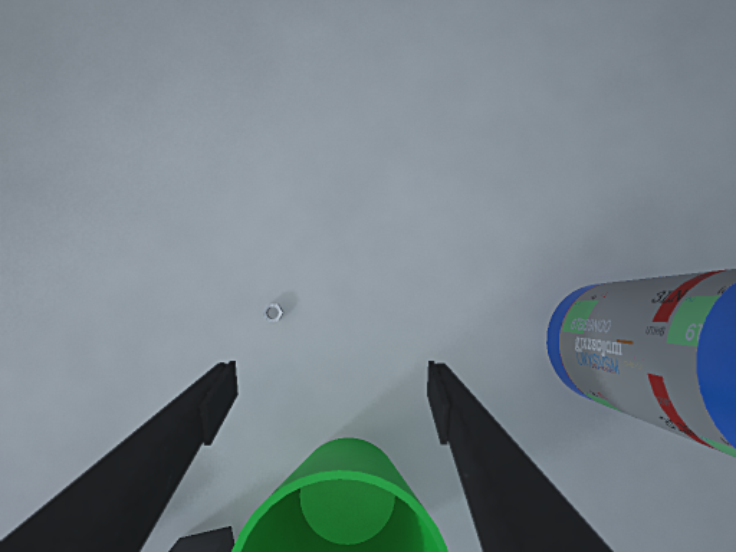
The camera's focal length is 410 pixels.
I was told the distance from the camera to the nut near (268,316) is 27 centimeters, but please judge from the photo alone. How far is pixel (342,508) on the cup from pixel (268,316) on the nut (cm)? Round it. I'd say 11 centimeters.
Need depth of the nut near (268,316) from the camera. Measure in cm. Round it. It's 23 centimeters away.
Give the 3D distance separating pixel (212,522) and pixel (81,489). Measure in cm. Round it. They're about 17 centimeters apart.
